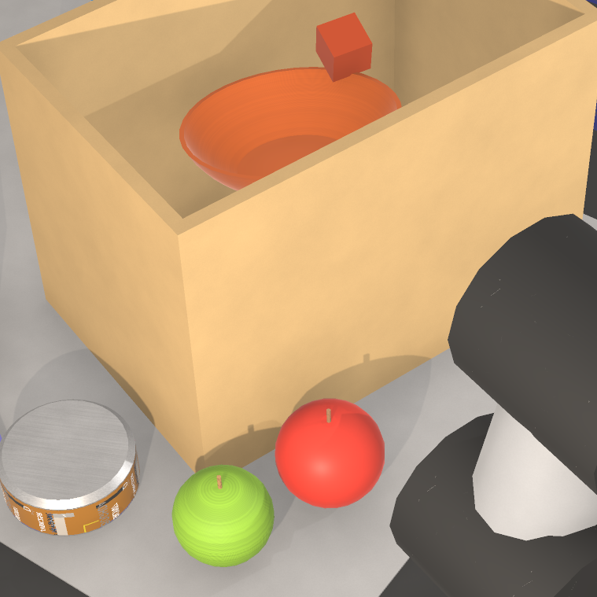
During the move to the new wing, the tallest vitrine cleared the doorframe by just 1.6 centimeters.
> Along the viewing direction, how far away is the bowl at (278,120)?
115.3 centimeters.
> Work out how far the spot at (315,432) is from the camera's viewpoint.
104.3 centimeters.
